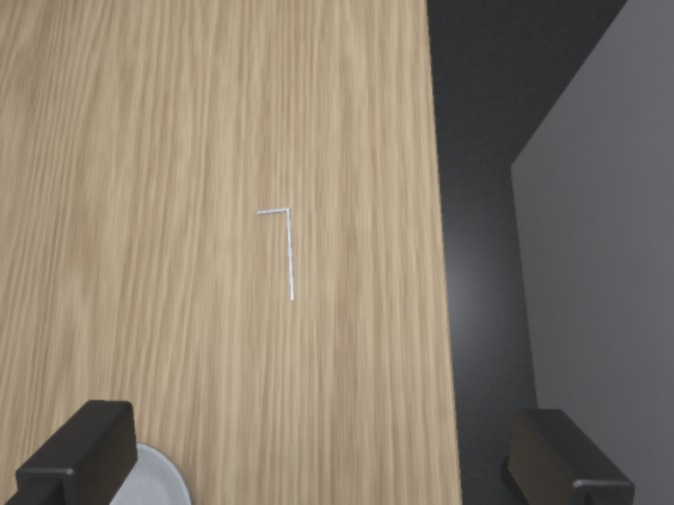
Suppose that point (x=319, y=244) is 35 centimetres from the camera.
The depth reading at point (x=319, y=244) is 35 centimetres.
